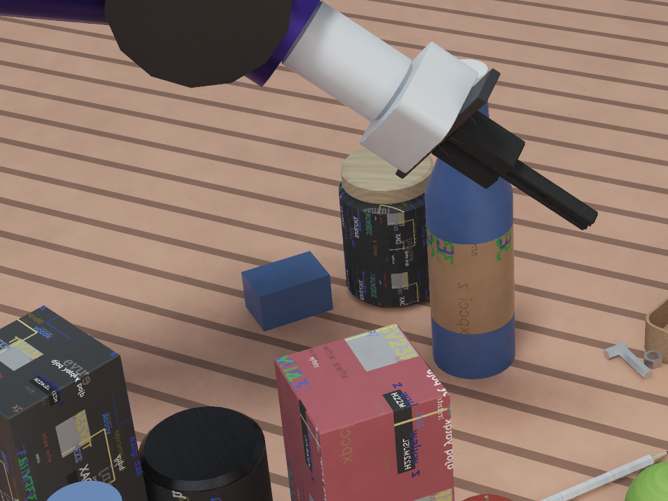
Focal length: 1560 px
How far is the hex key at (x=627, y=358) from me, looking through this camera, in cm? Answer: 110.5 cm
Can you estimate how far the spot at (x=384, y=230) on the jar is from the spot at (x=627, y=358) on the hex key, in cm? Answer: 19.9 cm
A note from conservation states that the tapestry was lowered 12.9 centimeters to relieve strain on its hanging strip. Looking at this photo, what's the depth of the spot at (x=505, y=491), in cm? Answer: 100.8 cm
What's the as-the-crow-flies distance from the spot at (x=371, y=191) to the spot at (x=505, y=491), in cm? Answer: 24.9 cm
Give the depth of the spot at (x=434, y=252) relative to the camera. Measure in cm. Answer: 106.6 cm
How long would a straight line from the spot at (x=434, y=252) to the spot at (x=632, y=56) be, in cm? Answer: 53.1 cm
